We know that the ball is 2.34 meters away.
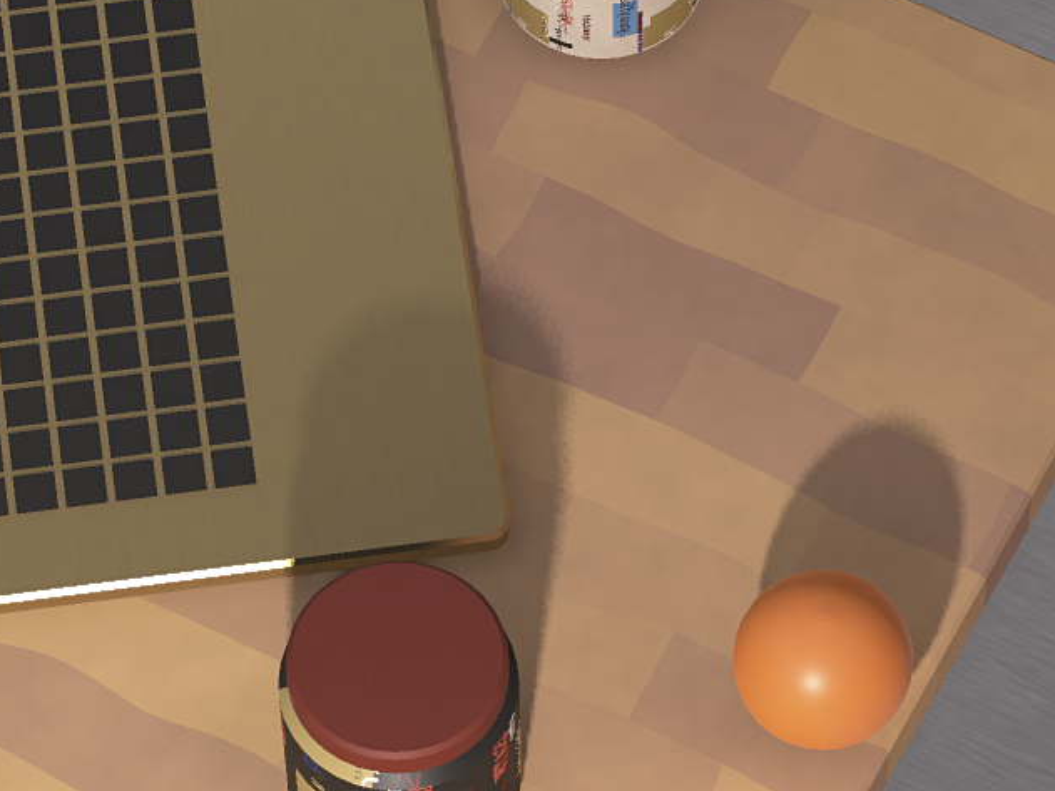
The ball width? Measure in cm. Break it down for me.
Depth ≈ 234.0 cm (your figure)
Edge pixels: (733, 658), (912, 658)
Apparent size = 912 − 733 = 179 px
Focal length ≈ 6380 px
Physical size = depth × apparent size ÷ focal length = 234.0 × 179 ÷ 6380 = 6.6 cm
